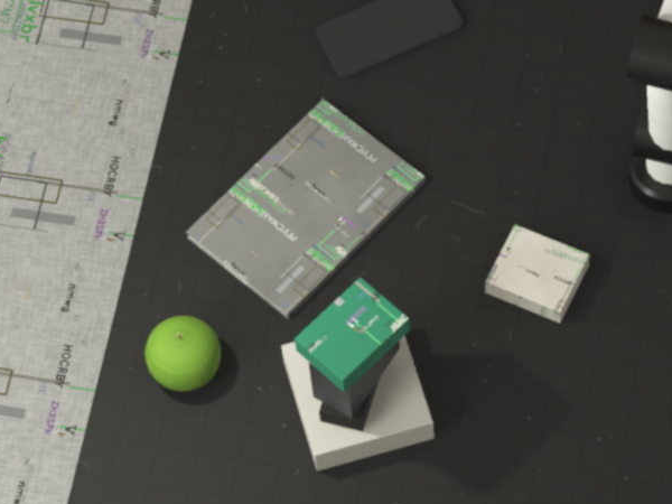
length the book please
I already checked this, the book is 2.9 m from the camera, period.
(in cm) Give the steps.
Depth = 290.0 cm (given)
Opposite edges: (236, 276), (373, 139)
Apparent size = √((373 − 236)² + (276 − 139)²) = 194 px
Focal length ≈ 2790 px
Actual size = depth × apparent size ÷ focal length = 290.0 × 194 ÷ 2790 = 20.2 cm
